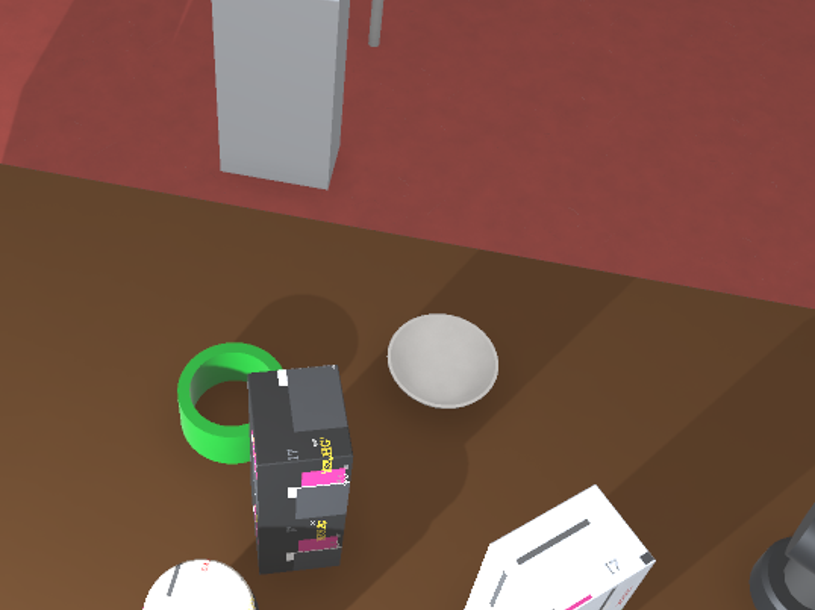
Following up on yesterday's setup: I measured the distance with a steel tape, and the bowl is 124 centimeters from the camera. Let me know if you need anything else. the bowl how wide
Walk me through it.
Distance = 124.0 cm (from the question)
Endpoints: (388, 361), (497, 361)
Size in the image = 497 − 388 = 109 px
Focal length ≈ 1040 px
Actual size = distance × size in the image ÷ focal length = 124.0 × 109 ÷ 1040 = 13.0 cm
